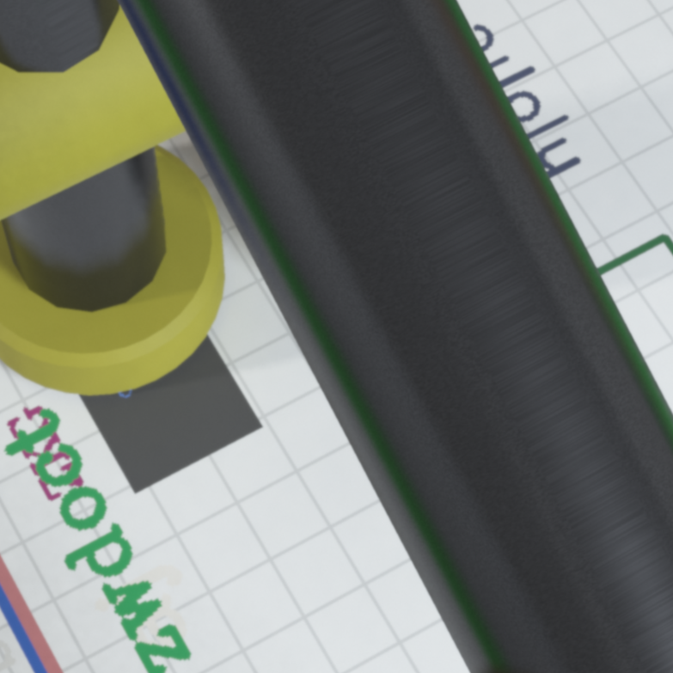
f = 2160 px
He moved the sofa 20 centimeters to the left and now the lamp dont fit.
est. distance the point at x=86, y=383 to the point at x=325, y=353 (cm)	43
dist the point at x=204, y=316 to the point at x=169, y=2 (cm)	43
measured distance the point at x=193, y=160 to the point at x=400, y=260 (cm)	50
